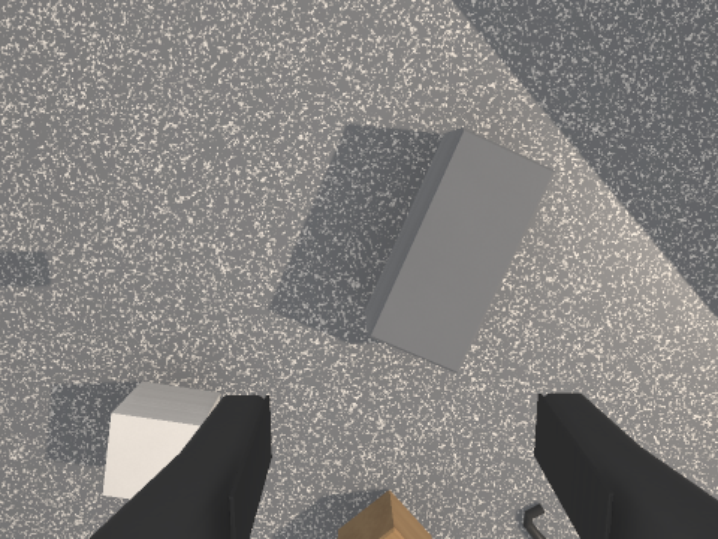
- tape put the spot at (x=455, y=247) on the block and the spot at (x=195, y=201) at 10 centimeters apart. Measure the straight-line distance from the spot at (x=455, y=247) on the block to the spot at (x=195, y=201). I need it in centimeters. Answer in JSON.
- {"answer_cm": 10}
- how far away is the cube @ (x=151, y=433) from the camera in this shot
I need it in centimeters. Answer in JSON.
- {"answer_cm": 21}
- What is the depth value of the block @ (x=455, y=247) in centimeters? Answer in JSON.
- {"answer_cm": 19}
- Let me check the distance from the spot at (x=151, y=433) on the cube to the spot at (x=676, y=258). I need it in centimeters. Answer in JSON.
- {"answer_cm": 21}
